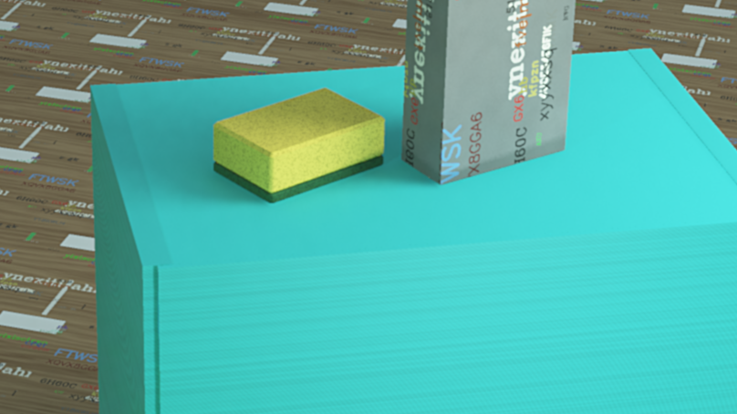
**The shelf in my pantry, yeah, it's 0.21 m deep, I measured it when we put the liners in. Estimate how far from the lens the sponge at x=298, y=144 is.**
Approx. 1.35 m.

